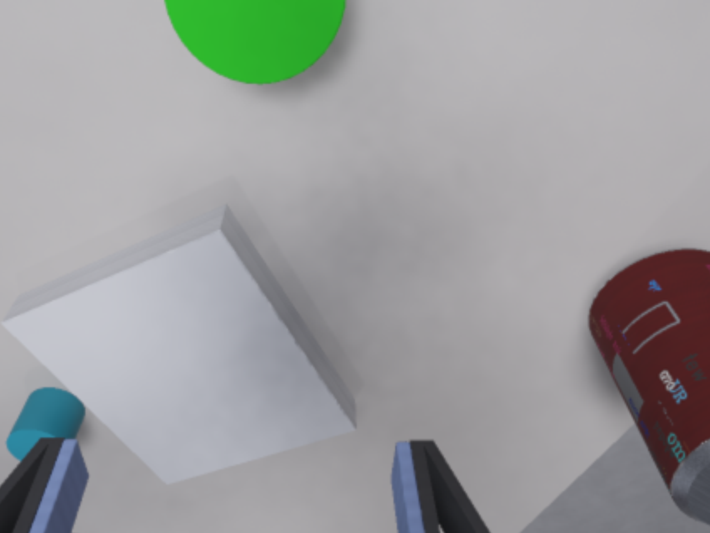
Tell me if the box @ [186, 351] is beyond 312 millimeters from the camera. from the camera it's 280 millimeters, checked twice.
no
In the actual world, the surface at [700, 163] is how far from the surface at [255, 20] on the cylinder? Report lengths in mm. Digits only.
183
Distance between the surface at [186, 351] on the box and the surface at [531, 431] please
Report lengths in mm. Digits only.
195
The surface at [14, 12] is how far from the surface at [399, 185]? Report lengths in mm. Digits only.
156
